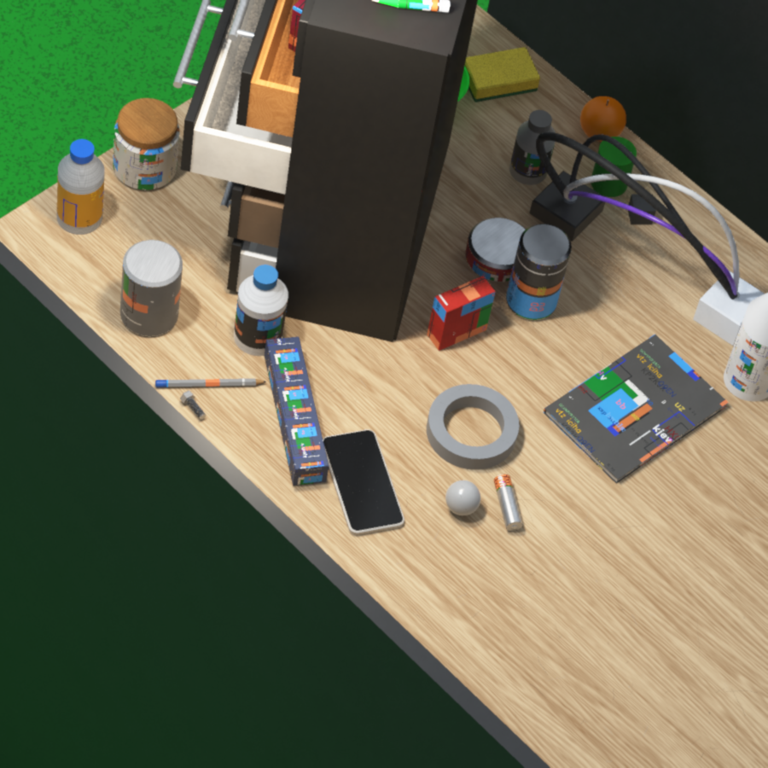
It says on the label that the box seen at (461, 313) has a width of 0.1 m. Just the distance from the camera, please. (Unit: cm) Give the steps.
Physical size = 10.0 cm (given)
Endpoints: (428, 327), (494, 298)
Size in pixels = sqrt((494 - 428)**2 + (327 - 298)**2) = 72 px
Focal length ~ 2820 px
Distance = focal length * physical size / size in pixels = 2820 * 10.0 / 72 = 391.7 cm
